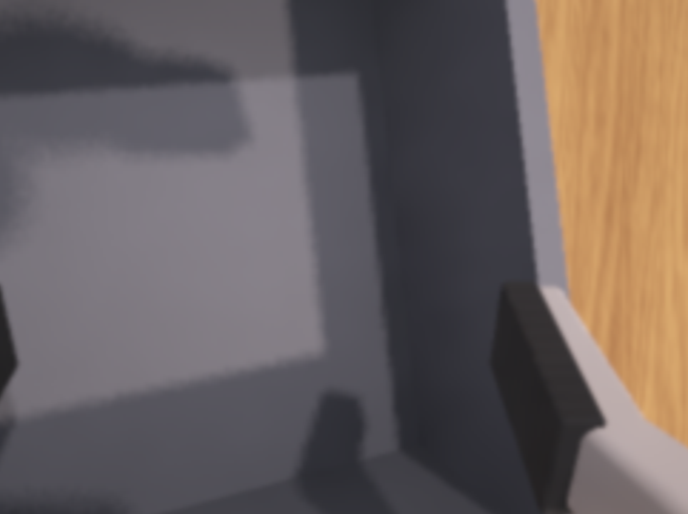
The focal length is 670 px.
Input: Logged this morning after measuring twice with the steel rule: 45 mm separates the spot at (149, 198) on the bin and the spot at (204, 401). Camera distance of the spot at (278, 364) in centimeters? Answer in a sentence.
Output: Seen from the camera, the spot at (278, 364) lies at a depth of 15.4 cm.
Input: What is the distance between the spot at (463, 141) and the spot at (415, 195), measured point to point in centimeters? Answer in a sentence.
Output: Taking depth into account, the spot at (463, 141) and the spot at (415, 195) are 2.6 cm apart.
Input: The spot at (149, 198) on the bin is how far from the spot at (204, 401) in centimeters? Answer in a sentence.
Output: The distance from the spot at (149, 198) on the bin to the spot at (204, 401) is 4.5 cm.
